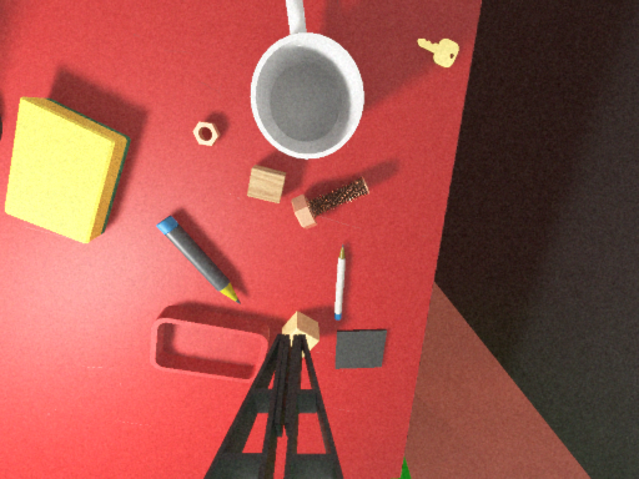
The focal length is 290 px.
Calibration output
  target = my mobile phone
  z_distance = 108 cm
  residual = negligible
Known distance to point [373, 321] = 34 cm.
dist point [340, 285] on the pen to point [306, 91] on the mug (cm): 19
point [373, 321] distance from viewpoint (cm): 34
